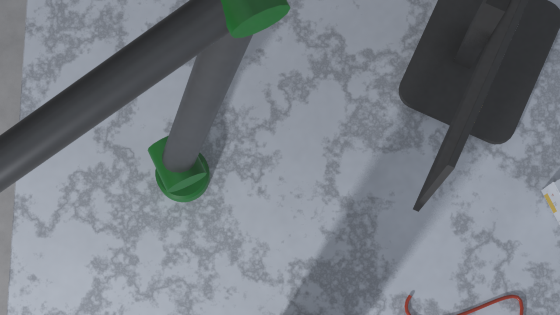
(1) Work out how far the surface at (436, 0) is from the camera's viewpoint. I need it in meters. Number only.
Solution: 1.73
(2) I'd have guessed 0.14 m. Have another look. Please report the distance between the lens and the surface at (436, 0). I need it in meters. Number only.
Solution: 1.73
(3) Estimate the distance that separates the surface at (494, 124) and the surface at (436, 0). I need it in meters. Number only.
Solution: 0.2
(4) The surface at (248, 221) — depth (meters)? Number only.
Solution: 1.68
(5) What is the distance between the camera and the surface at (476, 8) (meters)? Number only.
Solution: 1.72
